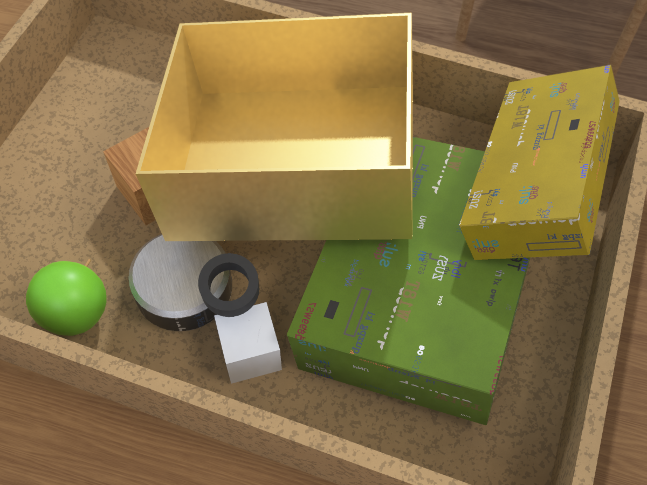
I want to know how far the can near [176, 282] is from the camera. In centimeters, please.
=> around 64.7 centimetres
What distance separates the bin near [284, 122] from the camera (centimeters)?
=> around 69.9 centimetres
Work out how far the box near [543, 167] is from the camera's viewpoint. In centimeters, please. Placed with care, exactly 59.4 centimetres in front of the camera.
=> 59.4 centimetres
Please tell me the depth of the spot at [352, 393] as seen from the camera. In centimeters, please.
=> around 63.6 centimetres
